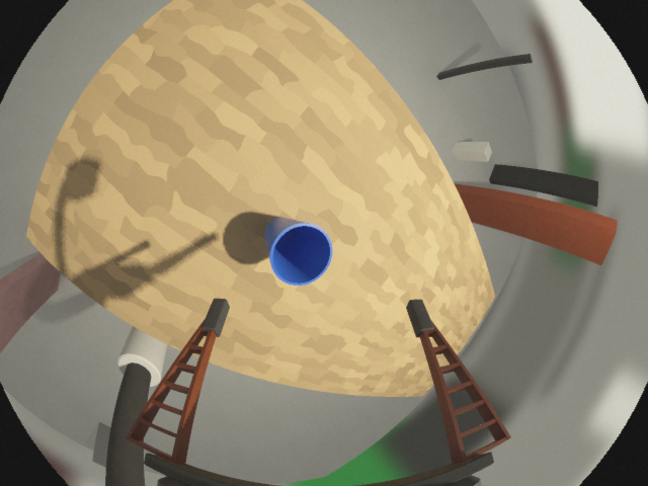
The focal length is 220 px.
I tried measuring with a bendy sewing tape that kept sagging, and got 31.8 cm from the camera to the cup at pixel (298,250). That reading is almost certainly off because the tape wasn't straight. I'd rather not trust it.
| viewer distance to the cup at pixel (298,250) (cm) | 30.2 |
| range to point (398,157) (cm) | 36.4 |
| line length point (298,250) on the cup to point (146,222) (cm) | 22.1 |
